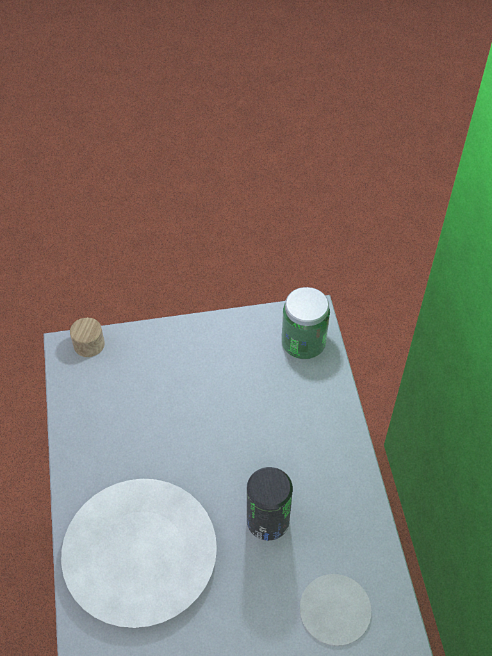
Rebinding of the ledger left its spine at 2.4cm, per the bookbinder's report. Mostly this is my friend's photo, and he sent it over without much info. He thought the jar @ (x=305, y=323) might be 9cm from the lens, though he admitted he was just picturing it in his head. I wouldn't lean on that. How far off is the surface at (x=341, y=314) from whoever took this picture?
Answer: about 241cm
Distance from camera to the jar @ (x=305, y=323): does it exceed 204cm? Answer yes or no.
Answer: no
